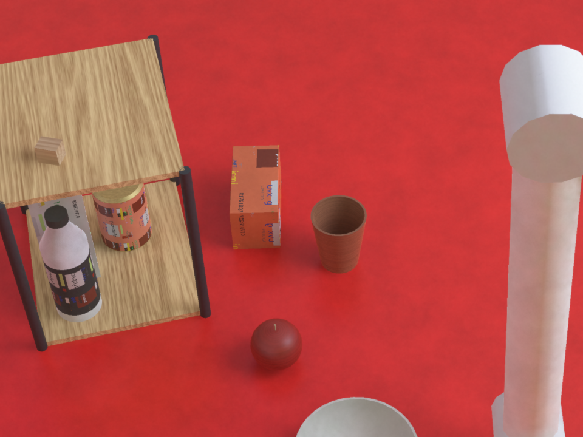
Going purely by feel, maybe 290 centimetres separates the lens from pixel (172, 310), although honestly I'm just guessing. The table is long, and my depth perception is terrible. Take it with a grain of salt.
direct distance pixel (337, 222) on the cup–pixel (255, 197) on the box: 12 centimetres
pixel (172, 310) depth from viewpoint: 176 centimetres
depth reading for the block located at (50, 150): 155 centimetres
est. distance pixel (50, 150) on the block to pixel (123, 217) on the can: 25 centimetres
